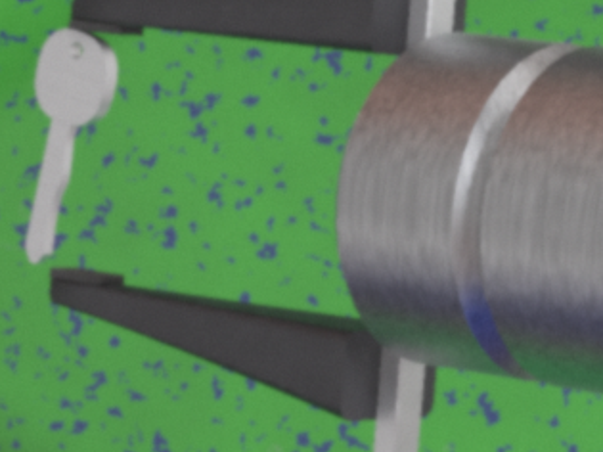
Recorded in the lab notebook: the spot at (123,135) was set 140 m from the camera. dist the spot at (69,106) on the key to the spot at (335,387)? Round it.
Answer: 11cm
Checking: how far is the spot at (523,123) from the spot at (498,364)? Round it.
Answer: 5cm
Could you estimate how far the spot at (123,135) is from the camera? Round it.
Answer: It looks closer to 137cm, so I'd double-check that 140 m.
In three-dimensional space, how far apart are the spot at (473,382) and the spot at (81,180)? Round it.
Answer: 14cm
